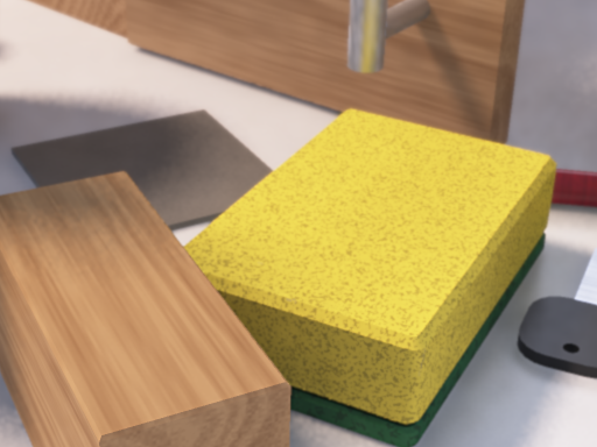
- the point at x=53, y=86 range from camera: 41cm
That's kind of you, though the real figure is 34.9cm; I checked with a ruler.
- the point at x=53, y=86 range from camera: 34.9cm
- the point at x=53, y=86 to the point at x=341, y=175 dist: 13.4cm
